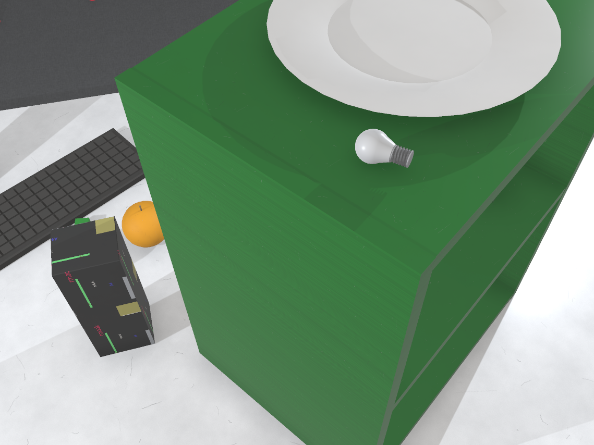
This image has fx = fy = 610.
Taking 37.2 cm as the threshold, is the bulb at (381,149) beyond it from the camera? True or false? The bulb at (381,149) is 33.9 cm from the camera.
false
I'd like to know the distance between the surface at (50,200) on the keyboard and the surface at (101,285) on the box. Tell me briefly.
29.6 cm
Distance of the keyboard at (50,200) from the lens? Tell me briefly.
Depth: 85.5 cm.
